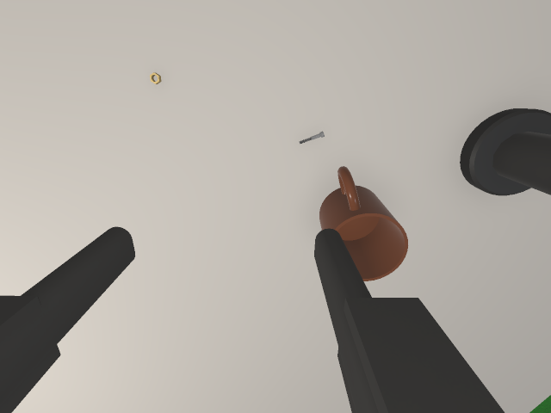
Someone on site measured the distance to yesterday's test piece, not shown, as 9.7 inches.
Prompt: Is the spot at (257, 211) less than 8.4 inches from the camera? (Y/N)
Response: N

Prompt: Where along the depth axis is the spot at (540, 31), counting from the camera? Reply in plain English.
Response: 9.5 inches.

